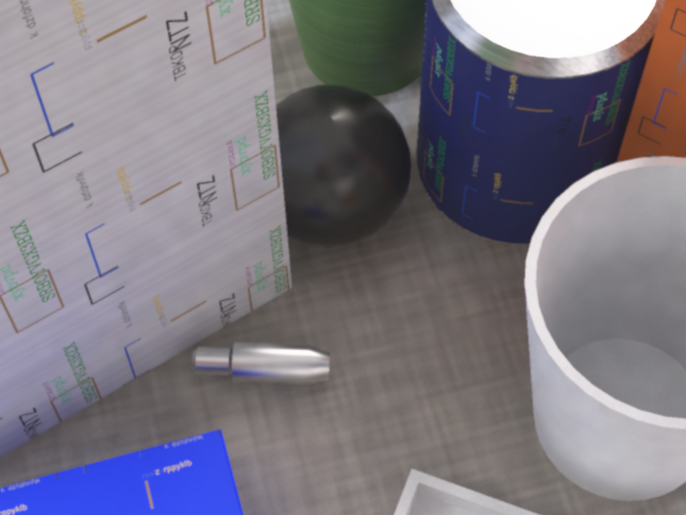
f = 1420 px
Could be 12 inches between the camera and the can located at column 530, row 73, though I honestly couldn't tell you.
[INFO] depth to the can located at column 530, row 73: 16.5 inches
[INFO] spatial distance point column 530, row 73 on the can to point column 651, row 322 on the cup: 4.3 inches
